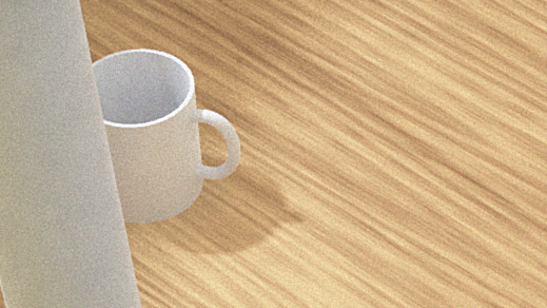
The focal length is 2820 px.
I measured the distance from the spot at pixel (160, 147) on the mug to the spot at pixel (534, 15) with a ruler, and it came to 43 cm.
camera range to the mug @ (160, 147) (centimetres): 240
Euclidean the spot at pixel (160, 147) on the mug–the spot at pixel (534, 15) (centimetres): 43
